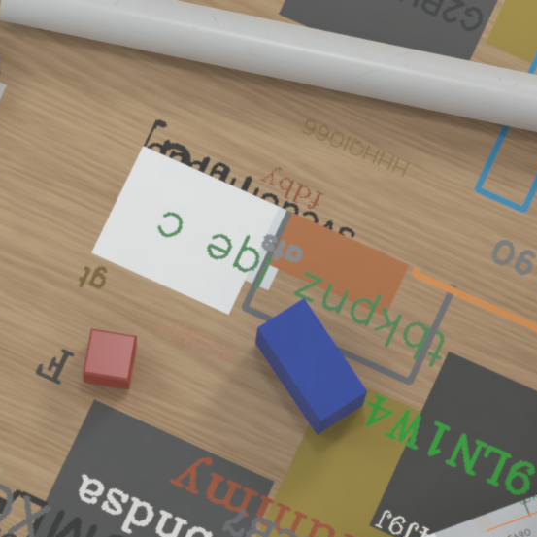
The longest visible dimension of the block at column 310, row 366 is 0.05 meters.
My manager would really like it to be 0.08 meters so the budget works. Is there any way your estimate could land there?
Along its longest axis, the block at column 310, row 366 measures 0.05 meters.
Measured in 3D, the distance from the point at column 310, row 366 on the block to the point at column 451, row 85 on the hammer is 0.14 meters.
